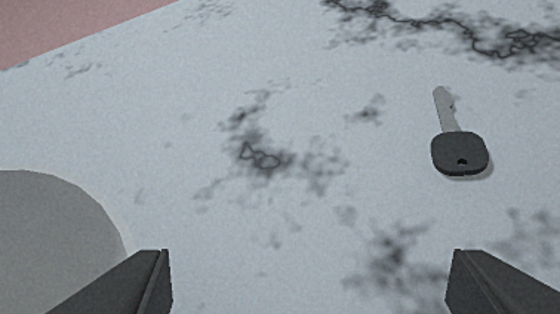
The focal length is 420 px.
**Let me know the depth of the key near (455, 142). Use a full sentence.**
The distance from the camera to the key near (455, 142) is 17.9 centimeters.

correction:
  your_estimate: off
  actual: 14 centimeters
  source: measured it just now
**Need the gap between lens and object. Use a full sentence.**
Seen from the camera, the key near (455, 142) lies at a depth of 14 centimeters.

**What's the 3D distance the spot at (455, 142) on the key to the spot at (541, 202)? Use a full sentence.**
From the spot at (455, 142) on the key to the spot at (541, 202) it is 3 centimeters.

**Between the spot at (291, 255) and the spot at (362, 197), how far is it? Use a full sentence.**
In the real scene, the spot at (362, 197) and the spot at (291, 255) are separated by 3 centimeters, point to point.

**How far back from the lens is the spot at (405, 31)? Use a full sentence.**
The distance between the lens and the spot at (405, 31) is 18.9 centimeters.

